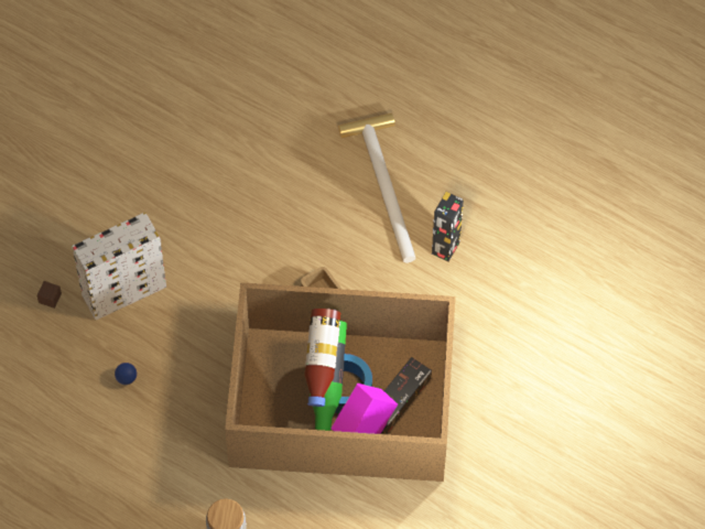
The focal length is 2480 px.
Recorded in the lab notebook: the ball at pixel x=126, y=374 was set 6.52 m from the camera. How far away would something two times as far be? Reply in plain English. That would be 13.04 m.
